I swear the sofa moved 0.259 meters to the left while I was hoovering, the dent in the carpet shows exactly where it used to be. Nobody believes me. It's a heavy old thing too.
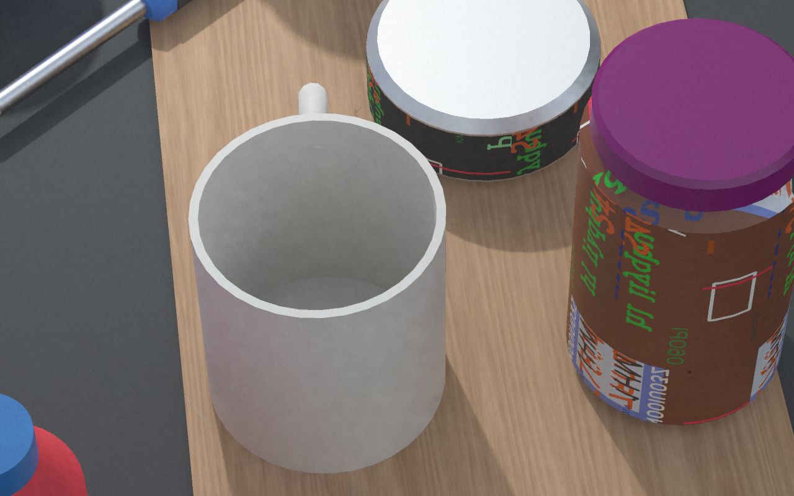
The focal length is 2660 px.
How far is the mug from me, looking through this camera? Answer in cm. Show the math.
Actual size ≈ 8.0 cm
Edge pixels: (195, 278), (445, 278)
Apparent size = 445 − 195 = 250 px
Depth = focal length × actual size ÷ apparent size = 2660 × 8.0 ÷ 250 = 85.1 cm
